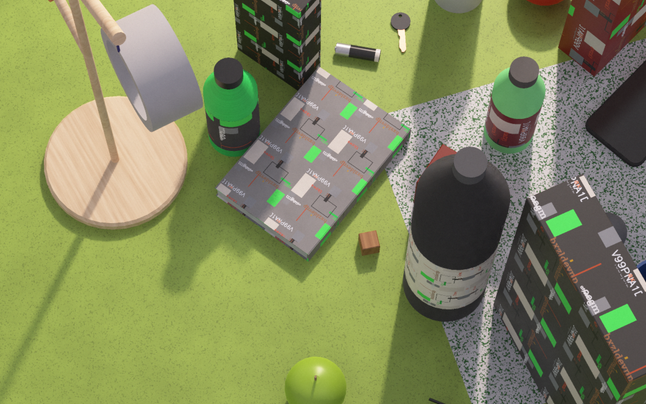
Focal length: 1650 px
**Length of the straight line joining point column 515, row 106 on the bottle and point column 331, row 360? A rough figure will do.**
Just about 0.3 meters.

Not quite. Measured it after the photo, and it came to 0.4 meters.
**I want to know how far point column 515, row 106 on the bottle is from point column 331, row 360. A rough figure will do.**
0.4 meters

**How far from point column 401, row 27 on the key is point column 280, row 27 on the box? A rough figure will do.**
I get 0.2 meters.

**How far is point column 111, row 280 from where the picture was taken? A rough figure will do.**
The camera is 2.2 meters from point column 111, row 280.

